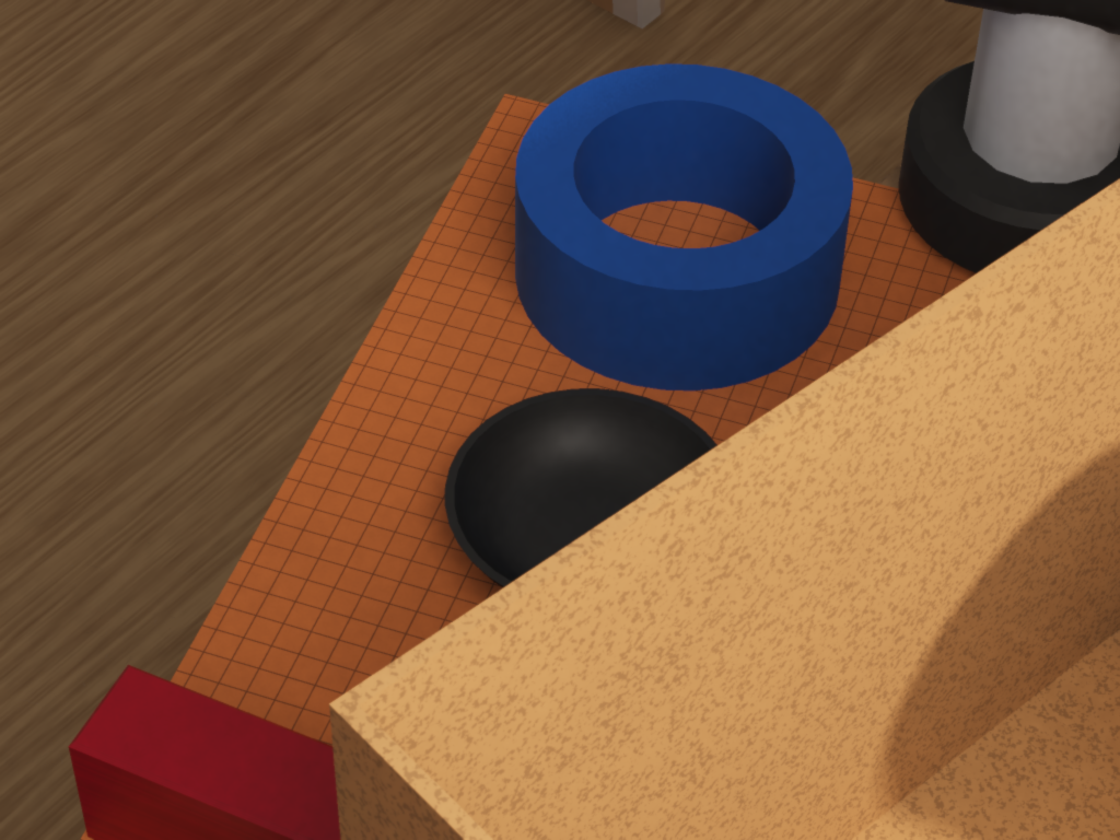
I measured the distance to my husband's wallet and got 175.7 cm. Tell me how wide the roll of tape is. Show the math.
Depth ≈ 87.4 cm
Edge pixels: (516, 221), (847, 233)
Size in pixels = sqrt((847 - 516)^2 + (233 - 221)^2) = 331 px
Focal length ≈ 2580 px
True size = depth * size in pixels / focal length = 87.4 * 331 / 2580 = 11.2 cm
